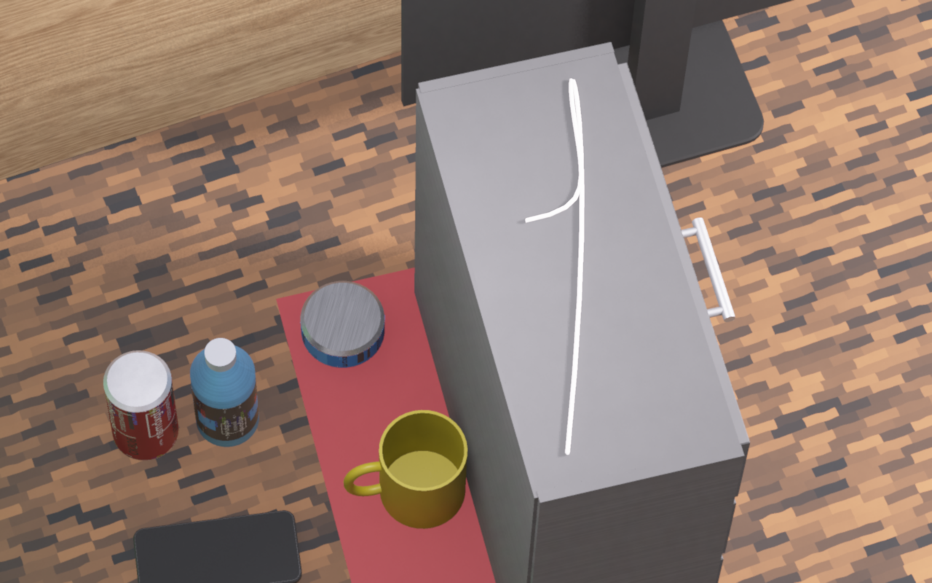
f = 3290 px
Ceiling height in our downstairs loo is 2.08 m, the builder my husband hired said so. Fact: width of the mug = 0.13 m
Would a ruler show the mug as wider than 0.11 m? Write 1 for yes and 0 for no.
1
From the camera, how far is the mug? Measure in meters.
The depth is 4.36 m.
